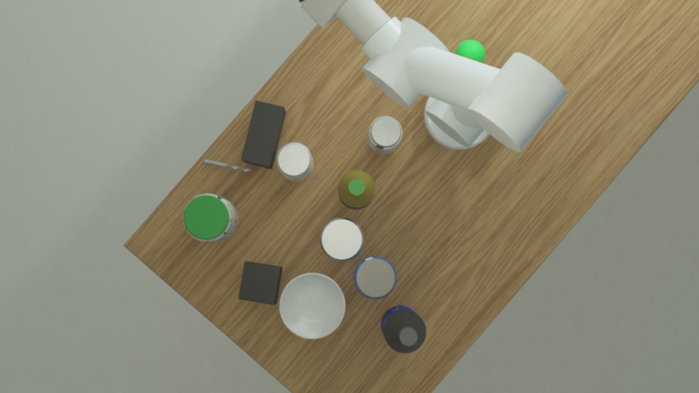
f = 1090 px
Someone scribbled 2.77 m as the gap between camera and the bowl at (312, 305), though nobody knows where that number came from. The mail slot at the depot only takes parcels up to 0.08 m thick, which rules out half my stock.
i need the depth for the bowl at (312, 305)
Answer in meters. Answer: About 2.13 m
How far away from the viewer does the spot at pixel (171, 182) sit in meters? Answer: About 2.77 m
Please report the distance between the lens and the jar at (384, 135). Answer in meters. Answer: About 2.01 m
